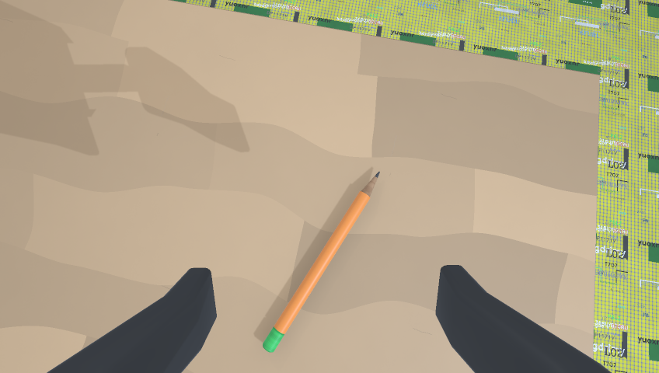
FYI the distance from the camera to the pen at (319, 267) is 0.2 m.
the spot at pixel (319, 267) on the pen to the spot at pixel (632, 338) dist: 1.31 m
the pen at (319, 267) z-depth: 0.2 m
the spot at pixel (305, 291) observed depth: 0.2 m
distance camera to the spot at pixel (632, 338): 1 m
